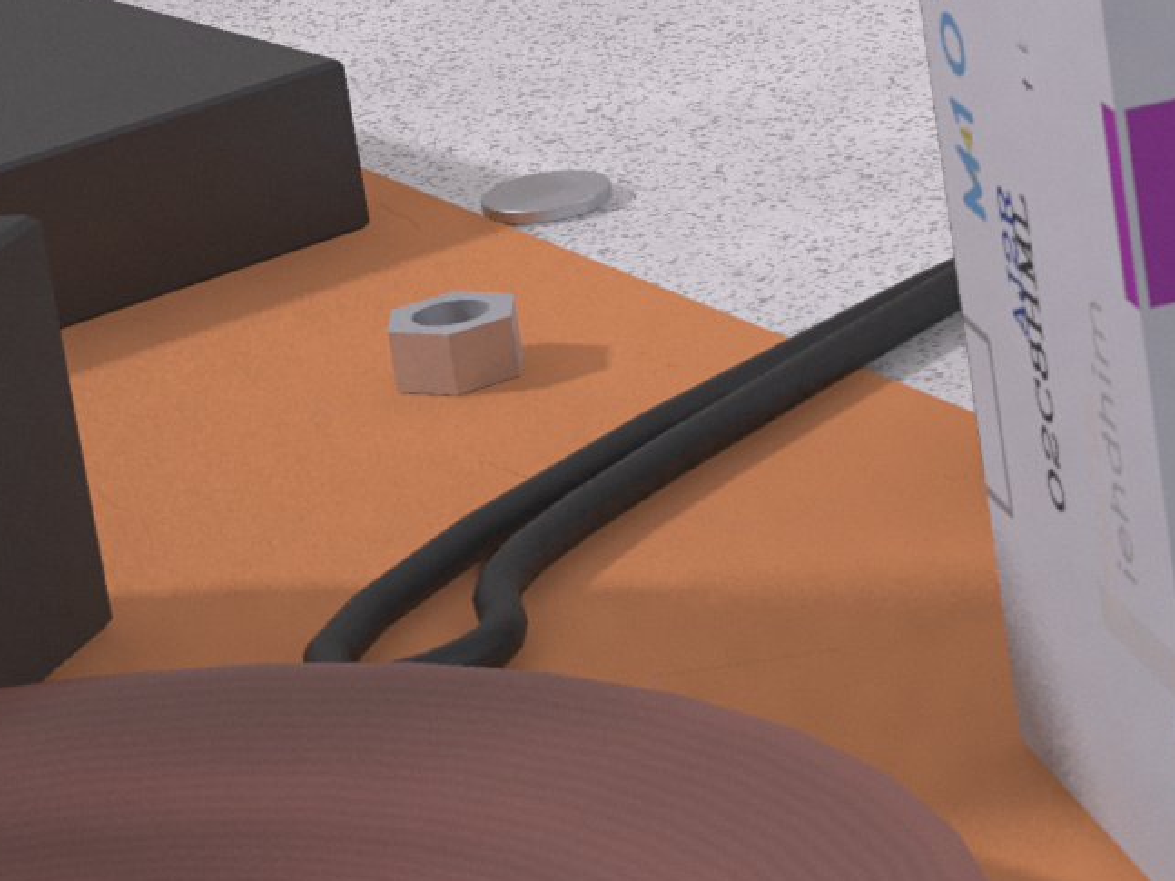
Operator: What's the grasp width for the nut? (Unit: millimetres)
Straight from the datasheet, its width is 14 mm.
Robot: 14 mm
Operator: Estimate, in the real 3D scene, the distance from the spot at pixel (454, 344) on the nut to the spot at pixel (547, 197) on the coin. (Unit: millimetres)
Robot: 66 mm
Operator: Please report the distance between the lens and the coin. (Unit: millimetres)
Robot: 734 mm
